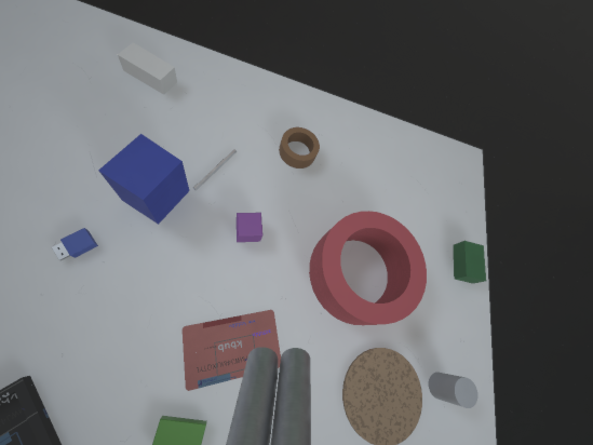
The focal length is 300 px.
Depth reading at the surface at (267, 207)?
33.9cm.
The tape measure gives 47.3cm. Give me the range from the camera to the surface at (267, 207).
47.3cm.
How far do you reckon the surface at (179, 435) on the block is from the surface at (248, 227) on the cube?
25.3cm.
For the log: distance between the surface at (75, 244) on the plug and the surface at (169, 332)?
16cm.
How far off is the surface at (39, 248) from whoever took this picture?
38.8cm.
